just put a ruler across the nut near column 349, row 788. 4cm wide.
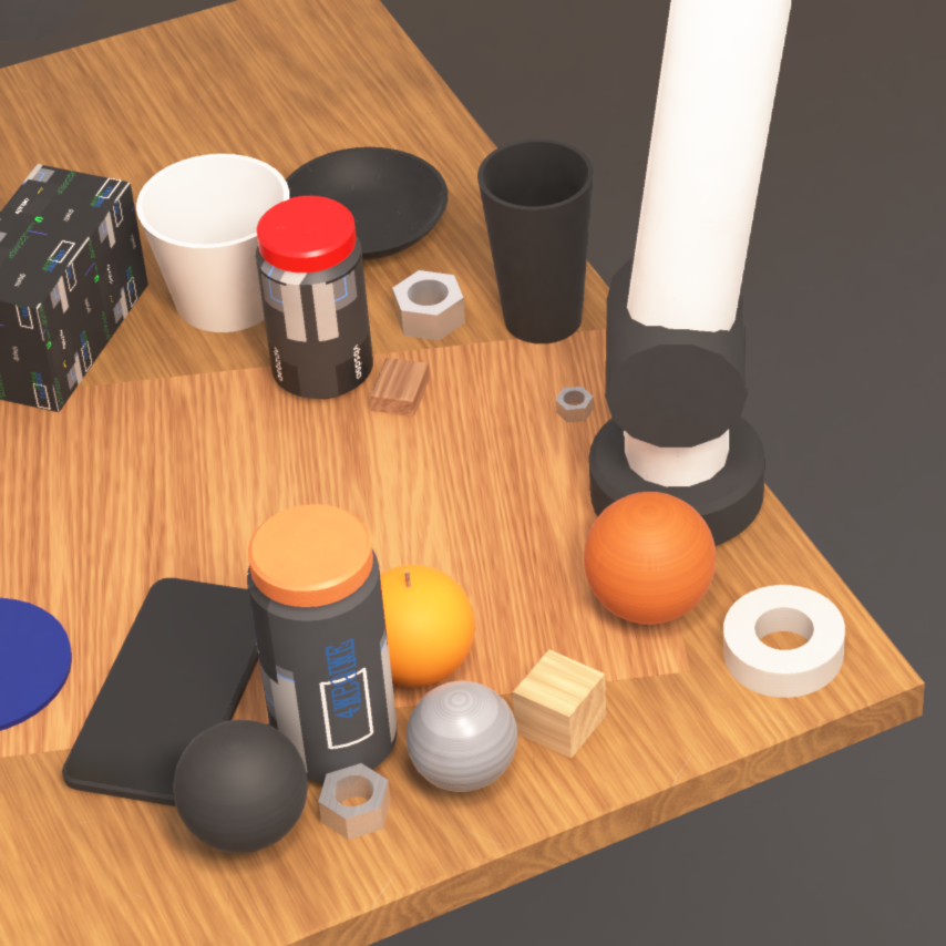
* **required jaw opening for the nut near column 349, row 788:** 4cm
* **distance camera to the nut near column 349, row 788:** 164cm
